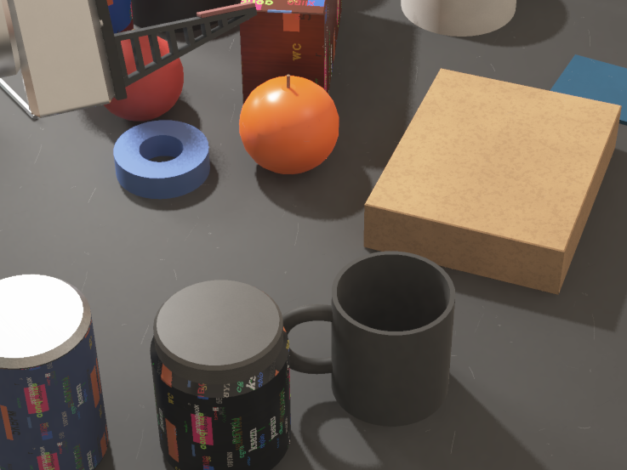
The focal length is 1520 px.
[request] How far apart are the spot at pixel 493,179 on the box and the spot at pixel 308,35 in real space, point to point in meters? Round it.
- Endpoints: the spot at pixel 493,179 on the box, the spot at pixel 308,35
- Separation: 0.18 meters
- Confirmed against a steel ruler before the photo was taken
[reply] 0.18 meters
